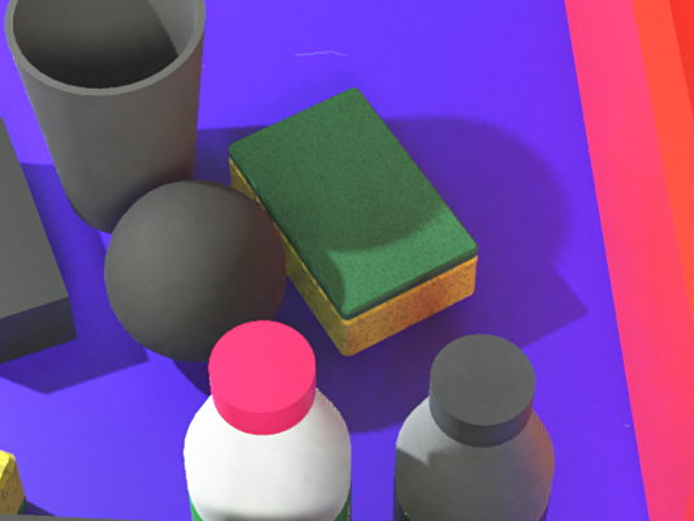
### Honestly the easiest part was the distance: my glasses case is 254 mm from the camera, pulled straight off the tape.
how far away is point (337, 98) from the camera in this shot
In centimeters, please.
Estimated at 79.3 cm.

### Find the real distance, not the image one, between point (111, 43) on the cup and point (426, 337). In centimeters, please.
About 16.5 cm.

